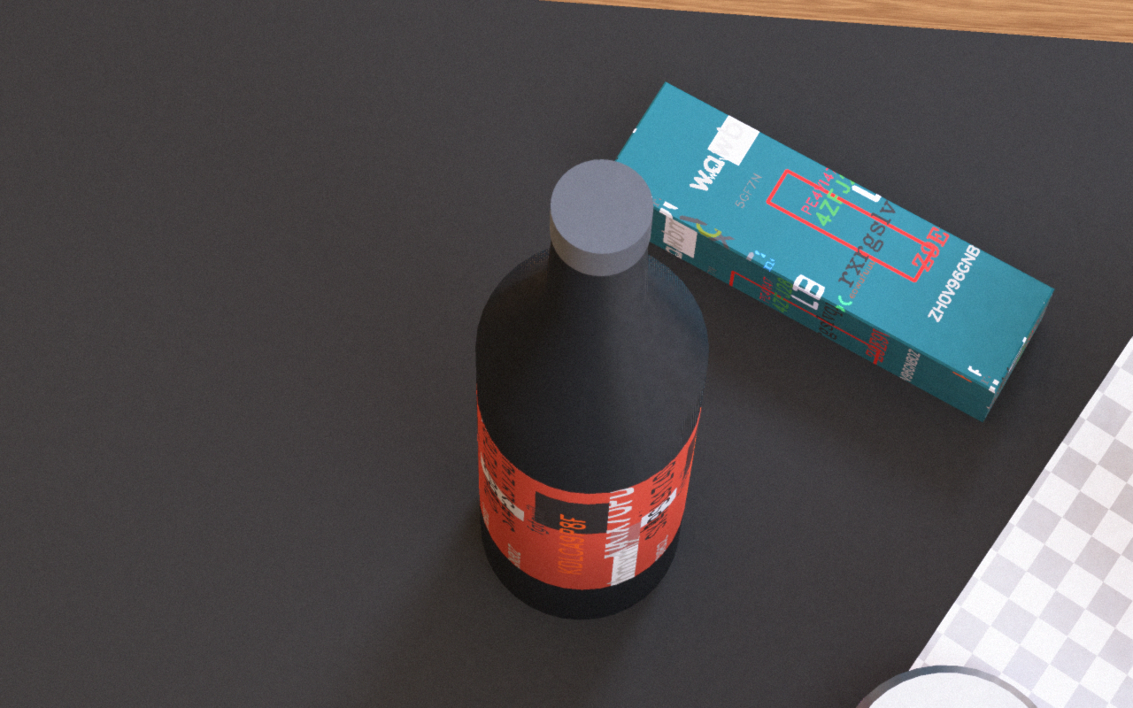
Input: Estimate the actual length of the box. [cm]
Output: around 17.2 cm
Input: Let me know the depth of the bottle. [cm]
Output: around 99.3 cm
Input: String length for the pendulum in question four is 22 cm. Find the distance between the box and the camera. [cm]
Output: around 120.3 cm
